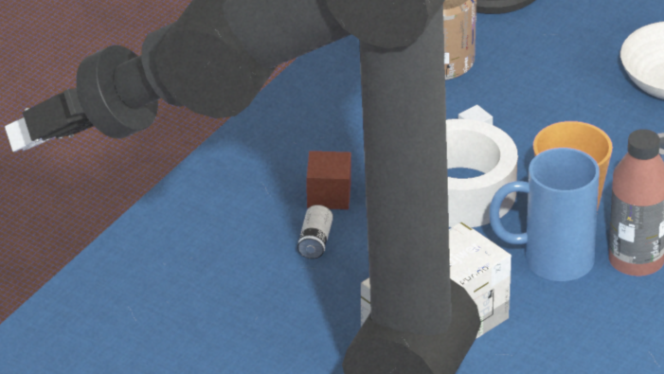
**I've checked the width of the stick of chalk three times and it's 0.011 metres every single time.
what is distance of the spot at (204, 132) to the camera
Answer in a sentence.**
Seen from the camera, the spot at (204, 132) lies at a depth of 5.3 metres.

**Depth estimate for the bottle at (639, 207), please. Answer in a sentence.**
The bottle at (639, 207) sits 3.78 metres from the camera.

